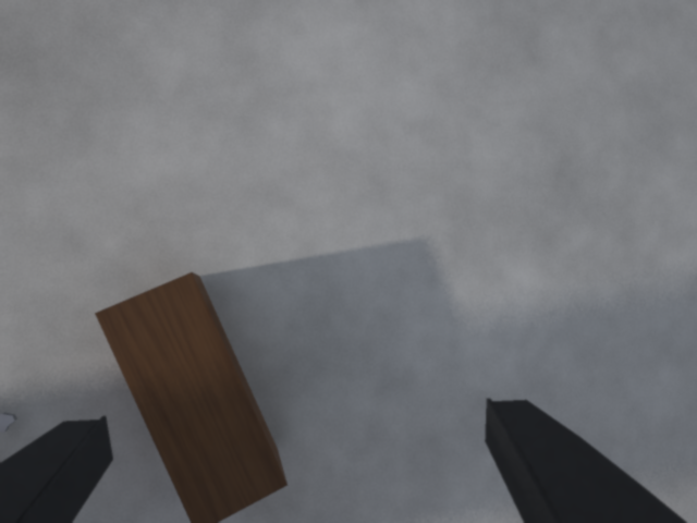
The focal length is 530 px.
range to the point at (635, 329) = 0.278 meters
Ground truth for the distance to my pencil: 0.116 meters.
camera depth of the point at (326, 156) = 0.249 meters
